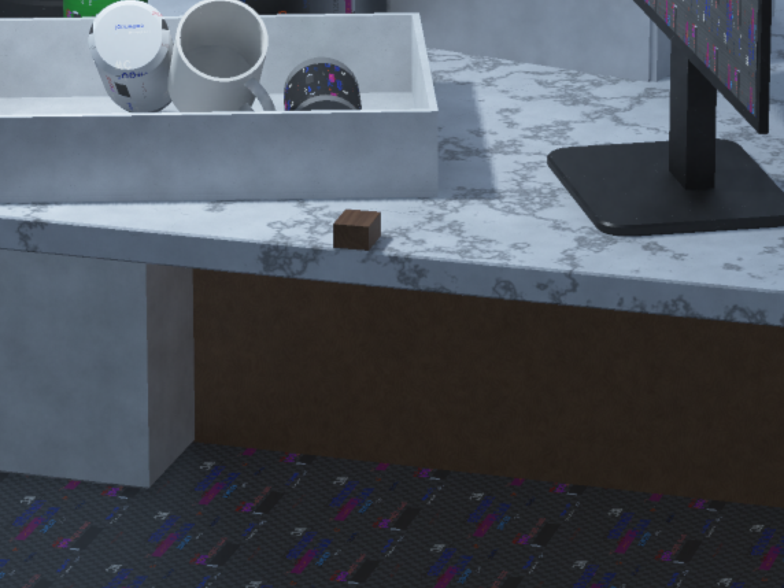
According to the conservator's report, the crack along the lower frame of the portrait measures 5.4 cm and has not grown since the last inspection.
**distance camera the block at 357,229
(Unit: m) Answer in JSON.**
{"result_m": 3.85}

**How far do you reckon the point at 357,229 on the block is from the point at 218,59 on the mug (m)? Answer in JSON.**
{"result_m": 0.29}

